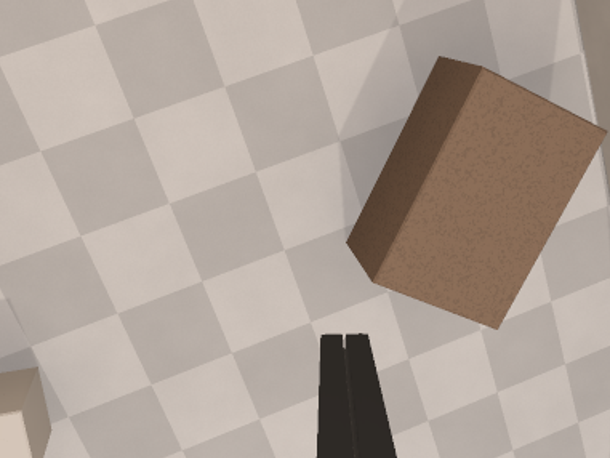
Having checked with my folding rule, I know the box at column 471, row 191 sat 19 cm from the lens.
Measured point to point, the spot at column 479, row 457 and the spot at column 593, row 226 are 10 cm apart.
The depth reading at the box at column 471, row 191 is 19 cm.
